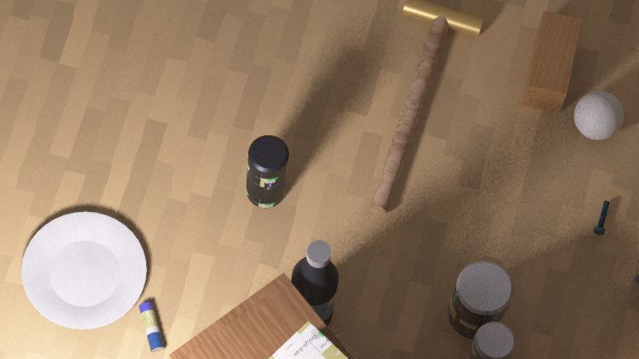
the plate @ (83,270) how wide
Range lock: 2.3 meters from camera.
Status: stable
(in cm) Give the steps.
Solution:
Depth: about 230.0 cm (given)
Edges: (22, 270), (145, 270)
Apparent size = 145 - 22 = 123 px
Focal length: about 2190 px
Real size = depth * apparent size / focal length = 230.0 * 123 / 2190 = 12.9 cm
